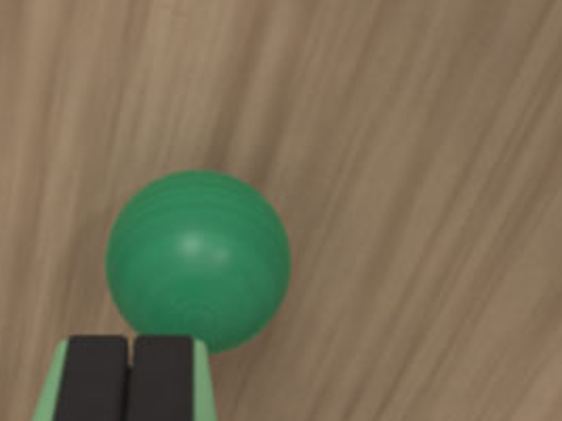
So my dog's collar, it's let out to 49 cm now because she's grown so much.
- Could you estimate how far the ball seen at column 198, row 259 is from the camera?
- About 16.6 cm
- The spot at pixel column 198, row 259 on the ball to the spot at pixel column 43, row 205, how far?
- About 5.6 cm
